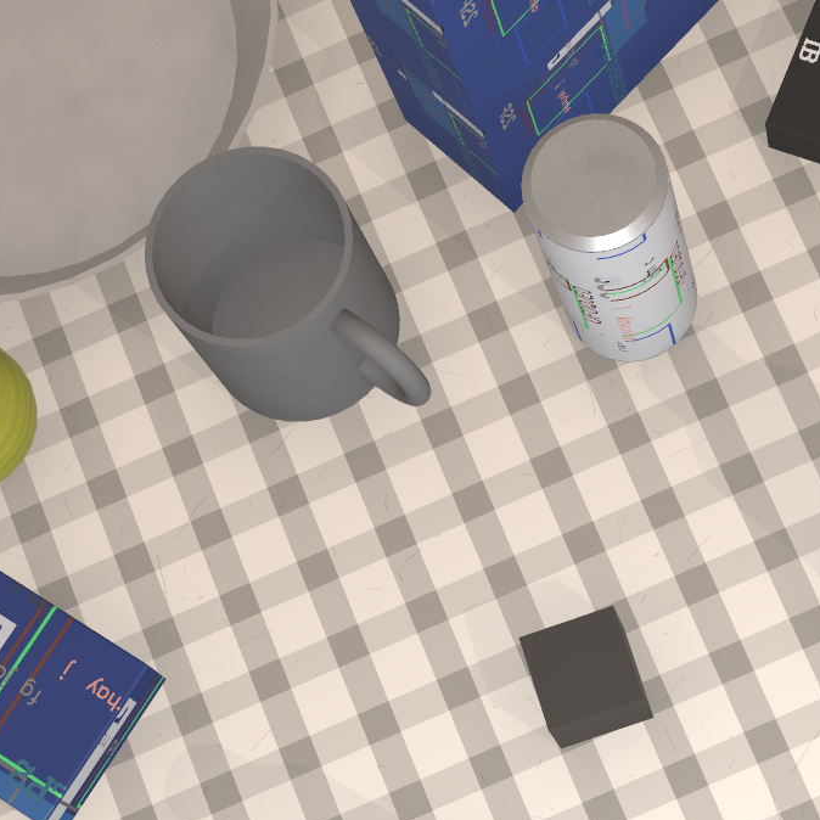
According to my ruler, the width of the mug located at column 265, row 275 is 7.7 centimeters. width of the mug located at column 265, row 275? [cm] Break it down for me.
Actual size = 7.7 cm (your figure)
So the width is 7.7 cm.
